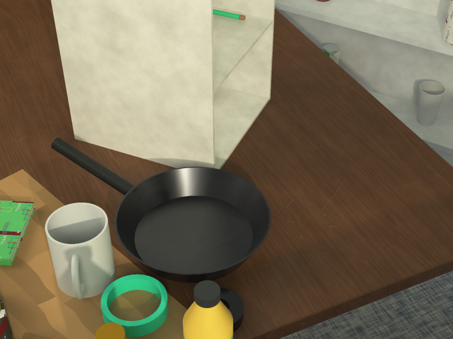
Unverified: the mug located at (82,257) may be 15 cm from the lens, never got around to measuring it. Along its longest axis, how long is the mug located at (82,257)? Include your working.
Depth ~ 101.8 cm
Opposite edges: (71, 203), (93, 296)
Apparent size = sqrt((93 - 71)**2 + (296 - 203)**2) = 96 px
Focal length ~ 710 px
Actual size = depth * apparent size / focal length = 101.8 * 96 / 710 = 13.8 cm
